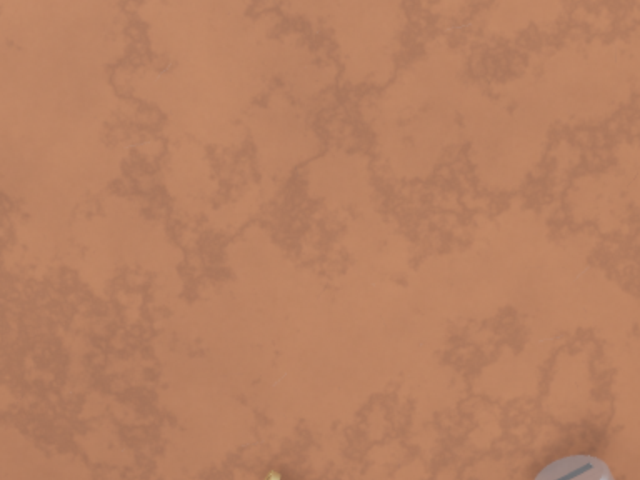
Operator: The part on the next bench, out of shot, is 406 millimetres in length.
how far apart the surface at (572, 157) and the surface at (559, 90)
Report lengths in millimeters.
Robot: approx. 32 millimetres
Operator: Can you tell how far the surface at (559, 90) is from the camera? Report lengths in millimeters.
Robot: approx. 361 millimetres
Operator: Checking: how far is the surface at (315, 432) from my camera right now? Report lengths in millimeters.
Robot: approx. 372 millimetres
